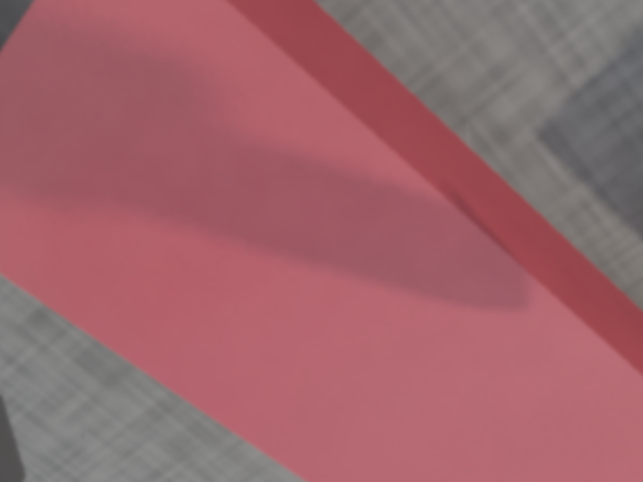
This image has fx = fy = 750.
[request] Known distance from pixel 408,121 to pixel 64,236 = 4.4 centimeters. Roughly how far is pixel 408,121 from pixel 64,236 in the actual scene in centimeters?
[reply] 4.4 centimeters
